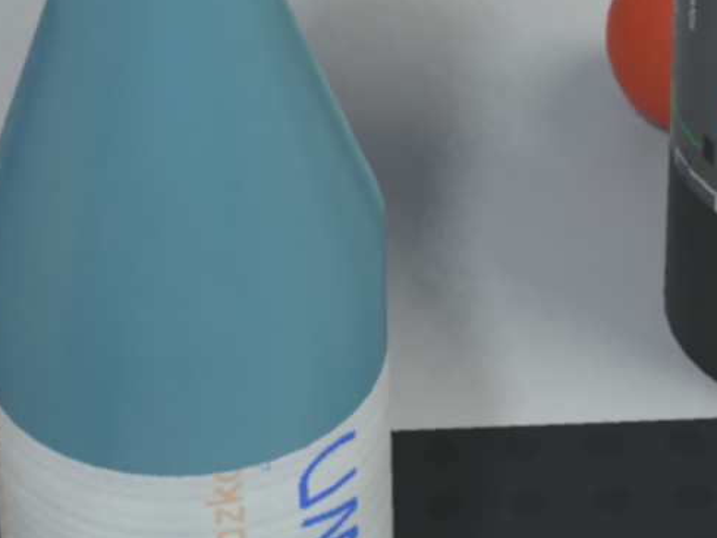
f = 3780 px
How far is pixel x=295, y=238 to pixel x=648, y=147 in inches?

Approx. 11 inches.

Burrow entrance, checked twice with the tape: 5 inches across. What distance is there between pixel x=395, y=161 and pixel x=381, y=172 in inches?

Approx. 0.2 inches.

